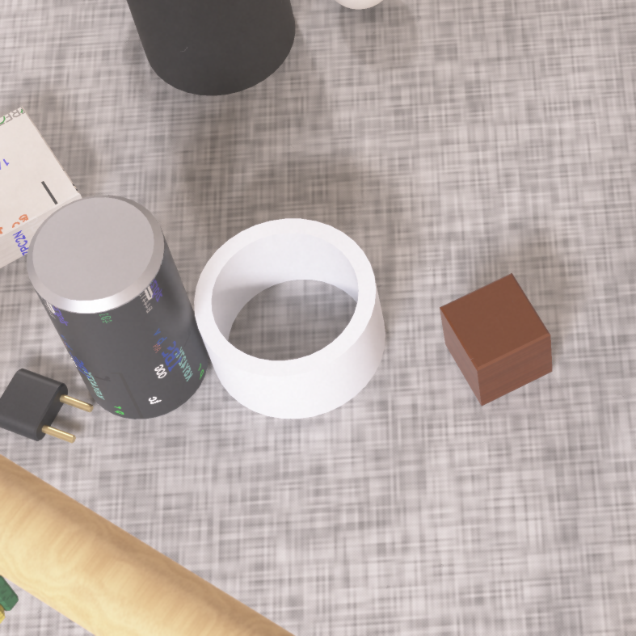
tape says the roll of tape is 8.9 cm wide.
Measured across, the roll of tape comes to 8.9 cm.
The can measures 6.3 cm across.
